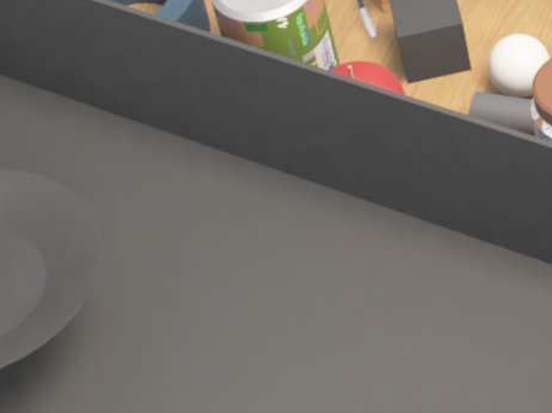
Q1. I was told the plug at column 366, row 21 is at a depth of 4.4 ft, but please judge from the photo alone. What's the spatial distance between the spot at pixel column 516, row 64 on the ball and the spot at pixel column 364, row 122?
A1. 0.4 ft.

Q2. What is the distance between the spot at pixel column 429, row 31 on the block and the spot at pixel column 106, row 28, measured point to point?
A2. 0.7 ft.

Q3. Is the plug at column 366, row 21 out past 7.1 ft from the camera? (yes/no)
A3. No.

